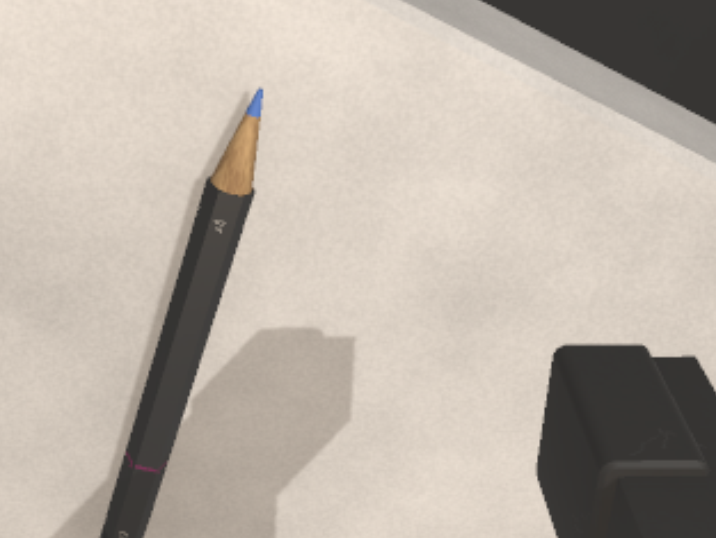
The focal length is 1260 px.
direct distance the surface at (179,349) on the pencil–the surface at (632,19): 846 millimetres.
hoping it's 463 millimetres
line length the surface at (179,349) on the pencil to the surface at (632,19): 846 millimetres.
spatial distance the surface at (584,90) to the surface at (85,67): 76 millimetres.
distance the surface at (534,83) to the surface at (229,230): 50 millimetres.
